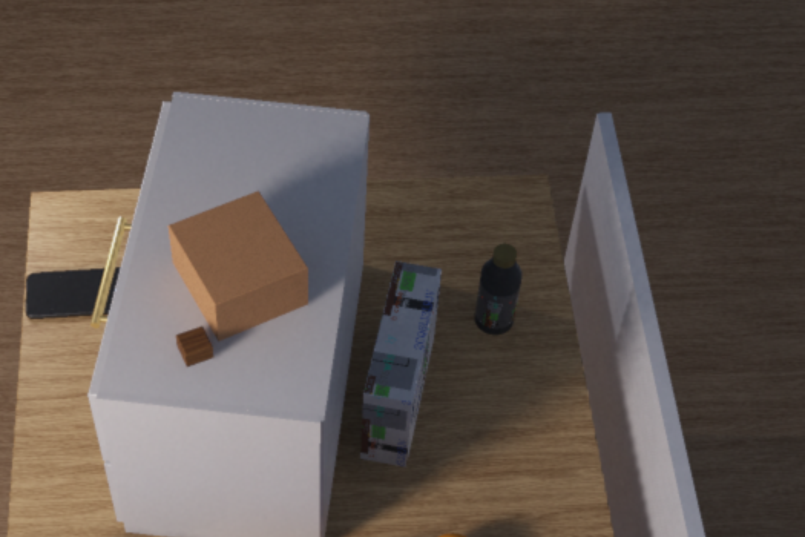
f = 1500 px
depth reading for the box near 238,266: 1.61 metres
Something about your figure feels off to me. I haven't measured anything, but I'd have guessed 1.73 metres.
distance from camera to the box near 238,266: 1.61 metres
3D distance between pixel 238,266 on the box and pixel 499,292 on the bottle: 0.46 metres
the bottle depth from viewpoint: 1.95 metres
